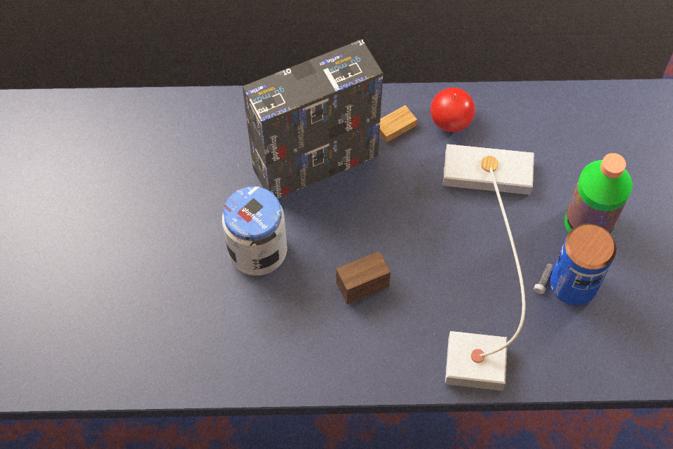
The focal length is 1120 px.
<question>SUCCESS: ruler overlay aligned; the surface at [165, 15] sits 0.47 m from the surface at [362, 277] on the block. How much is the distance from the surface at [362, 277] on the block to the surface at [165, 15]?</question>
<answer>0.47 m</answer>
